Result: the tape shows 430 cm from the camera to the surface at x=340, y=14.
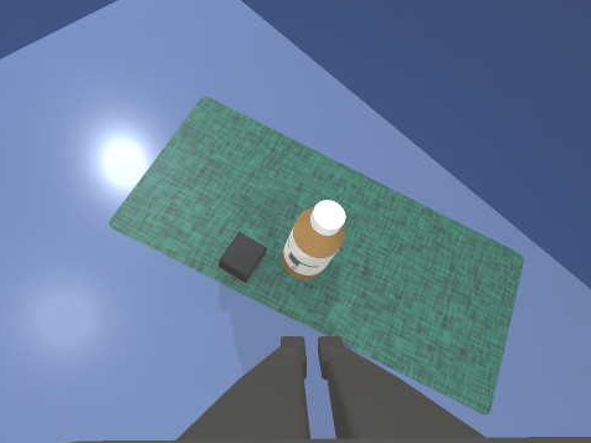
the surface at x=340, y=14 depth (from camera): 430 cm.
